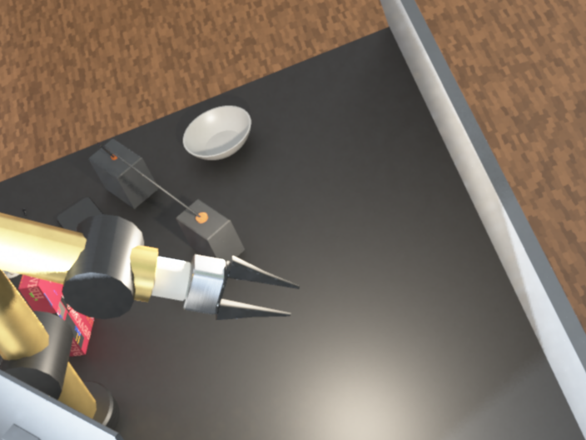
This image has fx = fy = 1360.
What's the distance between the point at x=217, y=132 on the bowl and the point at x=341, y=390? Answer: 0.7m.
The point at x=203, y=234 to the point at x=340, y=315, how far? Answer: 0.29m.
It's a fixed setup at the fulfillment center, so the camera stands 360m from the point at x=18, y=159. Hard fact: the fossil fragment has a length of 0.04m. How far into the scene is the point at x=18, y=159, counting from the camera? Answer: About 4.26m, going by the photo. Is 360m a typo?
